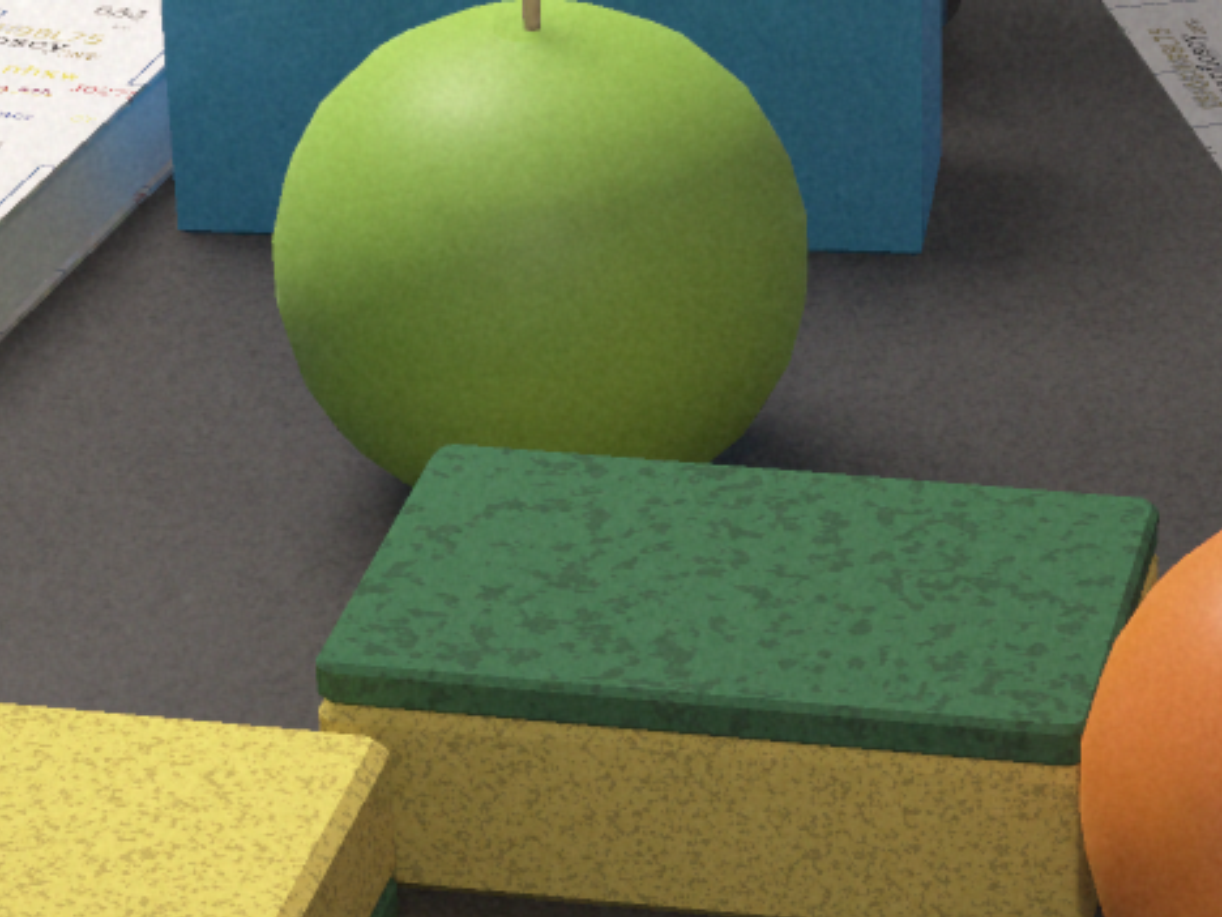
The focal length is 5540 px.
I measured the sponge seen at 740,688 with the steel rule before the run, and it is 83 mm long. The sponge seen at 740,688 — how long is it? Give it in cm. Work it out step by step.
True size = 8.3 cm (as stated)
There's nothing to calculate: the length is 8.3 cm.
